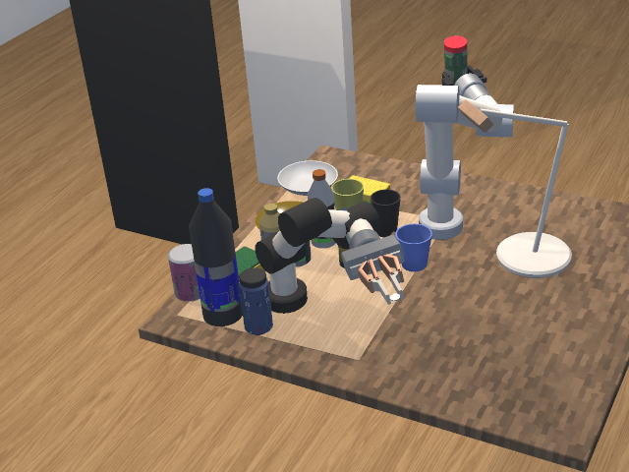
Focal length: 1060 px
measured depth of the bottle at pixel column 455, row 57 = 2.7 m
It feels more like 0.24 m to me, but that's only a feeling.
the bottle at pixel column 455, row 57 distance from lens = 2.7 m
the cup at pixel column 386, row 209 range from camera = 2.46 m
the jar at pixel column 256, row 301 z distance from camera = 2.18 m
